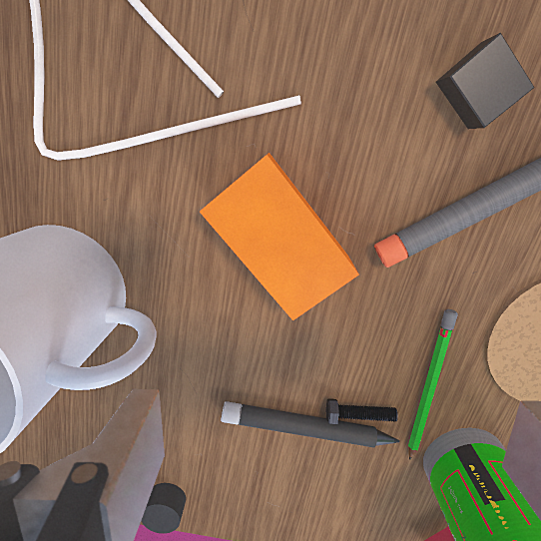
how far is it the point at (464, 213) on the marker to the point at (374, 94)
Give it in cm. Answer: 8.4 cm
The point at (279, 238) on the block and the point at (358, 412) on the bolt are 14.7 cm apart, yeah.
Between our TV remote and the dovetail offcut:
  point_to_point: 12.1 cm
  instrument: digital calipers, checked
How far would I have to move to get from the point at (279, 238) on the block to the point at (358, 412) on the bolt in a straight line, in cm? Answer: 14.7 cm
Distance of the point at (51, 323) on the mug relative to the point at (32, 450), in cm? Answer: 19.8 cm
